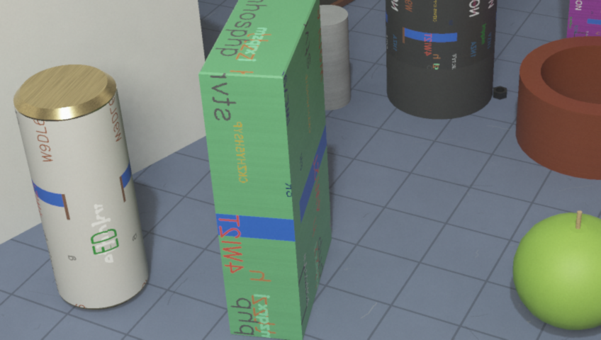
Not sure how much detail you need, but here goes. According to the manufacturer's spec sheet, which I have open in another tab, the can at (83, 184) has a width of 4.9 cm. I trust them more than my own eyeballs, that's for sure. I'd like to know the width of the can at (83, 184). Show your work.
Physical size = 4.9 cm (your figure)
No estimate is needed, so the answer is 4.9 cm.
